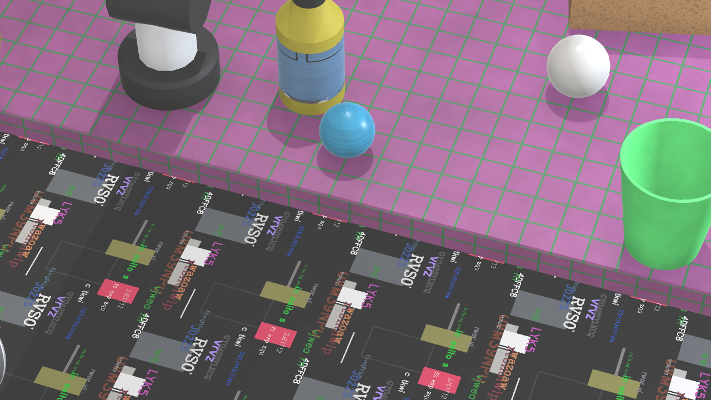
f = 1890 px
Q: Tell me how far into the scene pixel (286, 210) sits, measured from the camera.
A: 8 ft.
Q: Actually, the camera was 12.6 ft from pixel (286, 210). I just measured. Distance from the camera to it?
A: 12.6 ft.
